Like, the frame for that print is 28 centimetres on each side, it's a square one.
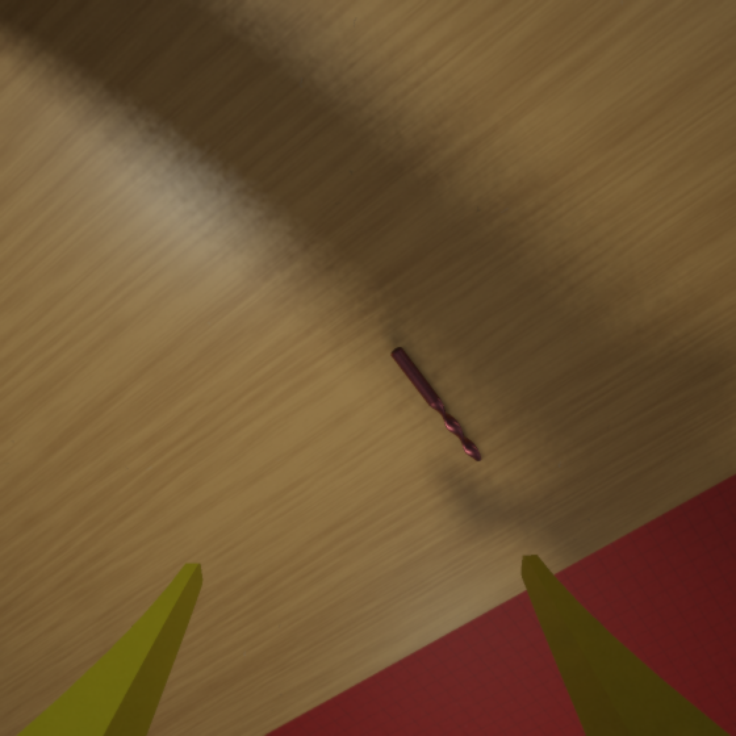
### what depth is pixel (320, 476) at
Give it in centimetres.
35.9 centimetres from the camera.

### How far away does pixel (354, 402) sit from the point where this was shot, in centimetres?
About 34 centimetres.

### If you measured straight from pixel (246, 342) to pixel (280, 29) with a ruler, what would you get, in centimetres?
Around 19.5 centimetres.

